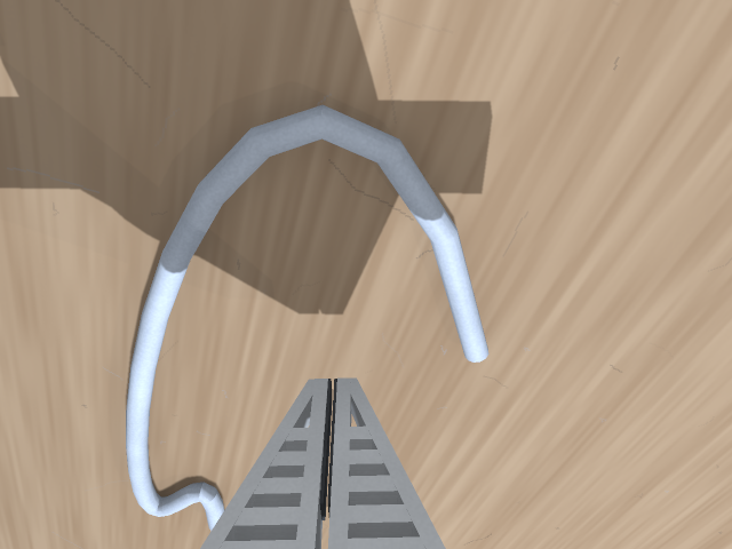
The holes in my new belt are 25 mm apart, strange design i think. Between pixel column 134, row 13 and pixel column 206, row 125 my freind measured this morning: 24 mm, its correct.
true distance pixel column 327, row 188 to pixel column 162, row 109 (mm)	39
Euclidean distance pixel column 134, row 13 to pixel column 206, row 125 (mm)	24
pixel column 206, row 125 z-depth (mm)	107
